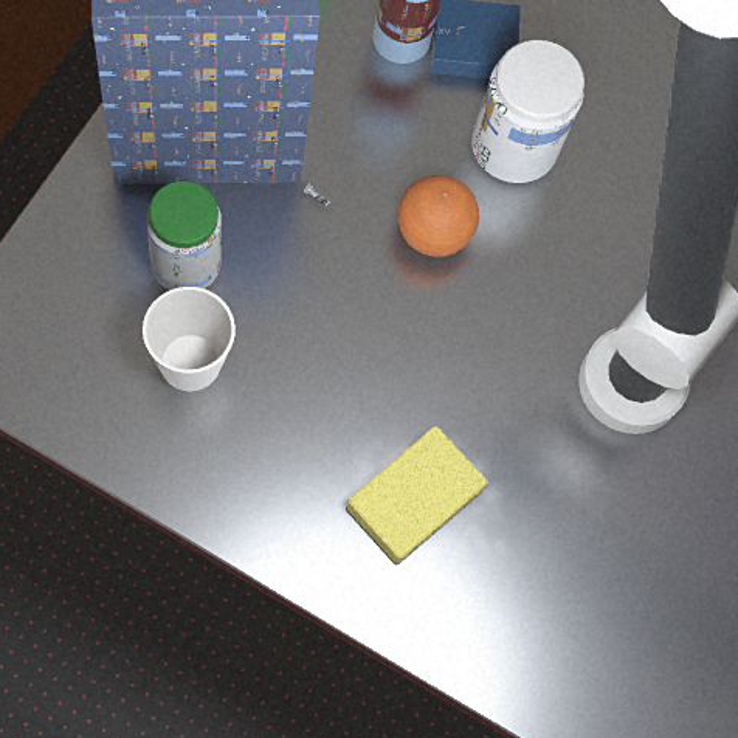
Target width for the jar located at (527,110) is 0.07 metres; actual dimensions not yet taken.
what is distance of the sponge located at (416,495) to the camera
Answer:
1.43 metres
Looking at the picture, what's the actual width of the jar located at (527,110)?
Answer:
0.09 metres
